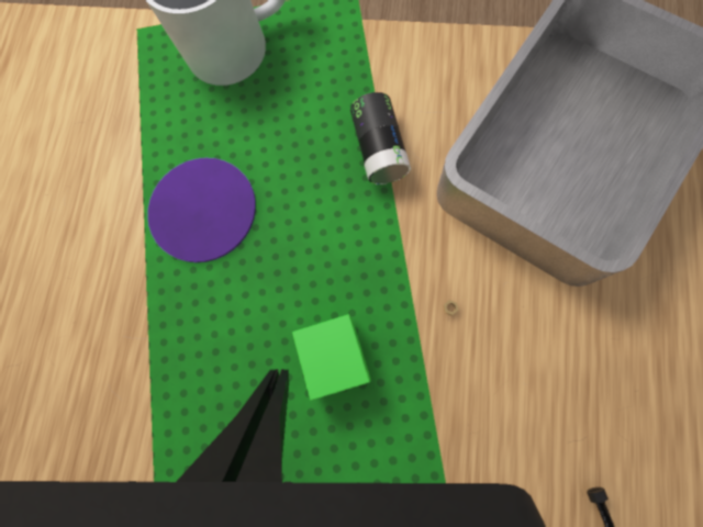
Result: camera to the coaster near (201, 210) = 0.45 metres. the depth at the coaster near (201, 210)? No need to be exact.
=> 0.45 metres.
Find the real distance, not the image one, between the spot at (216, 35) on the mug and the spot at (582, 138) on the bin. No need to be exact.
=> 0.37 metres.
